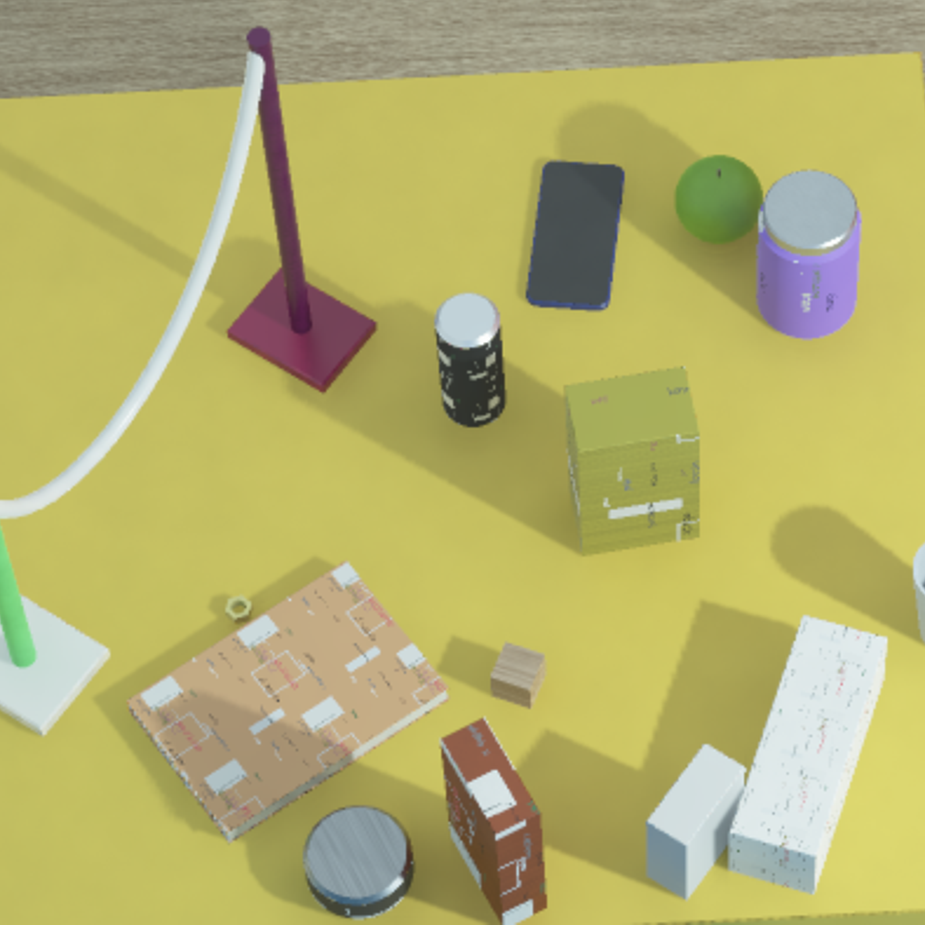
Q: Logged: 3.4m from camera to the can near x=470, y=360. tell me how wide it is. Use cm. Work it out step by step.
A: Distance = 340.0 cm (from the question)
Edges: (441, 363), (501, 357)
Size in the image = √((501 − 441)² + (363 − 357)²) = 60 px
Focal length ≈ 4220 px
True size = distance × size in the image / focal length = 340.0 × 60 / 4220 = 4.8 cm
